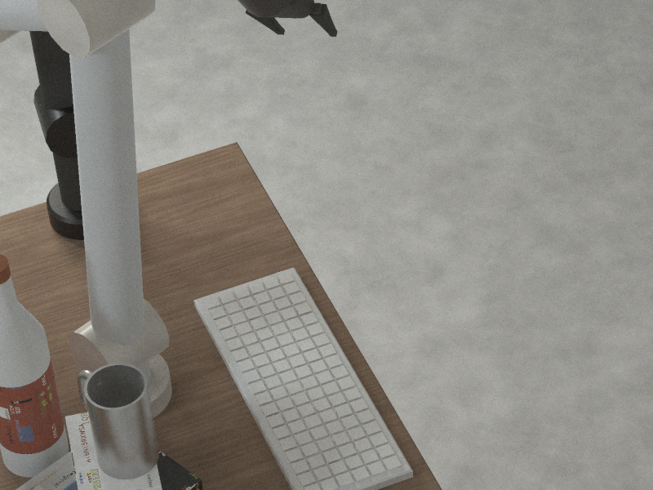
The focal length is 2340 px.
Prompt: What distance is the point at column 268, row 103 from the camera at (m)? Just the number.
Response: 4.03

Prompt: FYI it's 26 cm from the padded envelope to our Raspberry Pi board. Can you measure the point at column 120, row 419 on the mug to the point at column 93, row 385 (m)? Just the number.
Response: 0.06

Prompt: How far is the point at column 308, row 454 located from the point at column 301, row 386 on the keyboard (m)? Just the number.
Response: 0.11

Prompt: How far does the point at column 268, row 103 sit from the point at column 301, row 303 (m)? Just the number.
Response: 1.28

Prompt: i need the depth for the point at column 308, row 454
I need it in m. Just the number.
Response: 2.62

